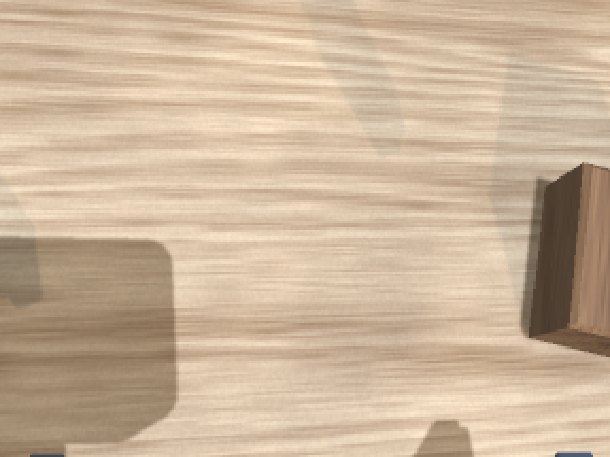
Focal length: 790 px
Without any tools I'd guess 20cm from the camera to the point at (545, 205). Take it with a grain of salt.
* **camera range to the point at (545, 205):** 18.9cm.
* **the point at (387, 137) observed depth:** 18.9cm.
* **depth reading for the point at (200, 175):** 17.9cm.
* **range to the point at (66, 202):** 17.2cm.
